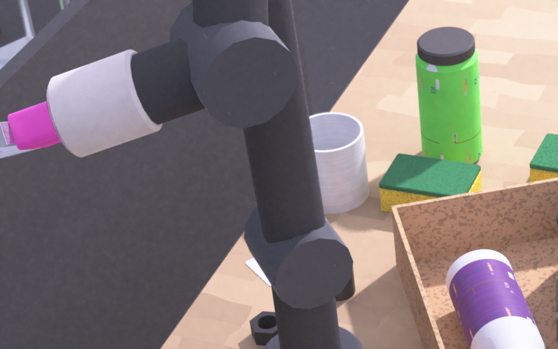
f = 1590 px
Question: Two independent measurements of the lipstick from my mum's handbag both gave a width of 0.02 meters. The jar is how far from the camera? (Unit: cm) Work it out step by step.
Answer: Real size: about 6.7 cm
Endpoints: (418, 97), (479, 94)
Size in the image = sqrt((479 - 418)^2 + (97 - 94)^2) = 61 px
Depth = focal length * real size / size in the image = 1590 * 6.7 / 61 = 174.6 cm
